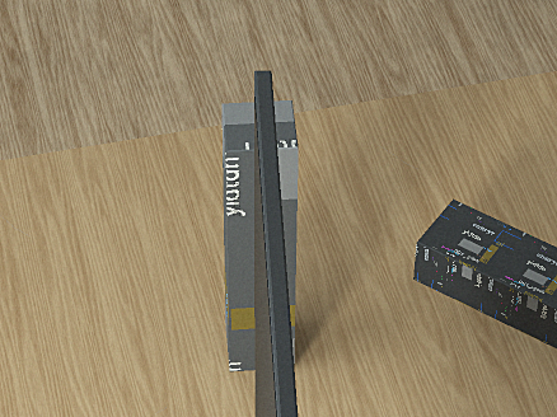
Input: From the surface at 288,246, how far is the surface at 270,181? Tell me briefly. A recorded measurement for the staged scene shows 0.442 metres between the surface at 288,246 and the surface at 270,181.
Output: I get 0.442 metres.
